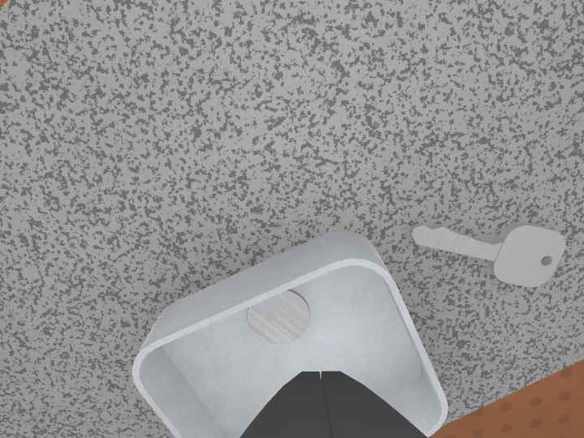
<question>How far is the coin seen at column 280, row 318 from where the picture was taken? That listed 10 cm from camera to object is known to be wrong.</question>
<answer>about 13.7 cm</answer>
